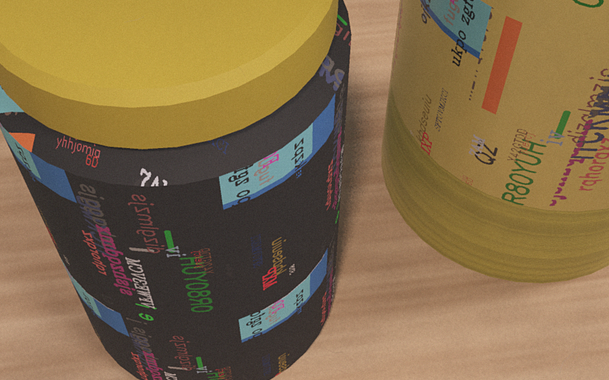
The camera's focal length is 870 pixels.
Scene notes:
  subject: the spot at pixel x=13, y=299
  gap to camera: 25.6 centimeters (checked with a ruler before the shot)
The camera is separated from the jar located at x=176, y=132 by 14.3 centimeters.
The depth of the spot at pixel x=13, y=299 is 25.6 centimeters.
